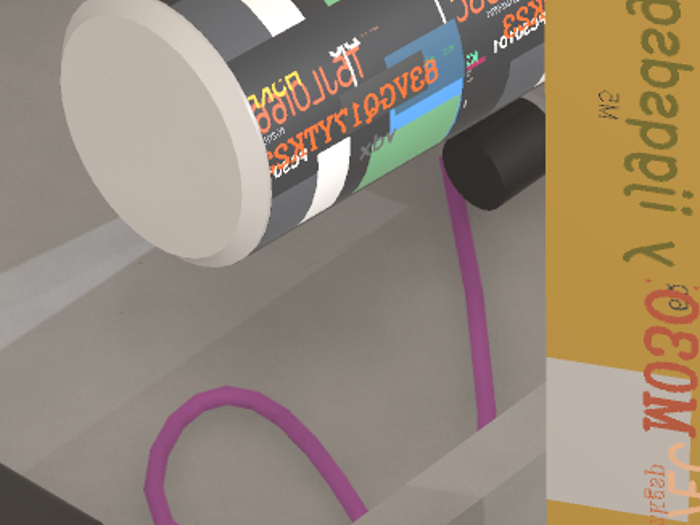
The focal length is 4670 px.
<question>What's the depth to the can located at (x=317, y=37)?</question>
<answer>101 centimetres</answer>
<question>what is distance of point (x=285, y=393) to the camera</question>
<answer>104.1 centimetres</answer>
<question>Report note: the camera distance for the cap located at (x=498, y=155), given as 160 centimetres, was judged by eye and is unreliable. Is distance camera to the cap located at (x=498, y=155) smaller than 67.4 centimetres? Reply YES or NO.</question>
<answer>NO</answer>
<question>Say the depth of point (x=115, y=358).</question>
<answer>105.2 centimetres</answer>
